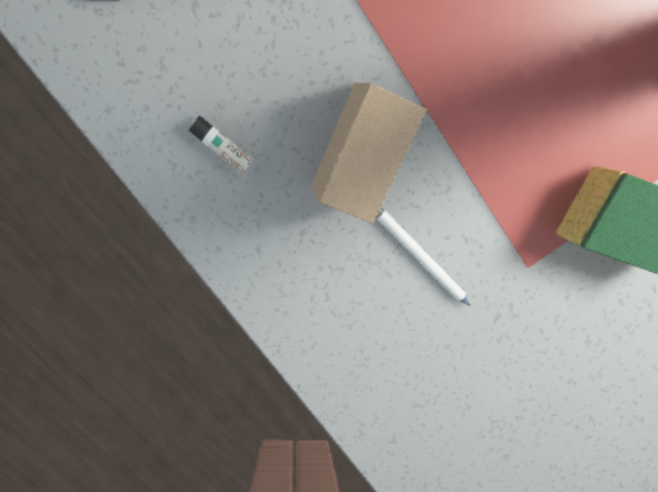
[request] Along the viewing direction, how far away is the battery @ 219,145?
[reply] approximately 14.2 inches
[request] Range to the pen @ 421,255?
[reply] approximately 16.3 inches
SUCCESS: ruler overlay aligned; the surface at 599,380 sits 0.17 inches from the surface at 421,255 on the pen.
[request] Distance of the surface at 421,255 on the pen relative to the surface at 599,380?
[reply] Roughly 9.5 inches. The 0.17 inches figure must have the wrong number or unit.
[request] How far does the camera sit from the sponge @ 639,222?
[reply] approximately 15.3 inches
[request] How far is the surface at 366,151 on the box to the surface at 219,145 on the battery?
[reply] approximately 4.4 inches
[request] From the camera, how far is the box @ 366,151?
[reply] approximately 13 inches
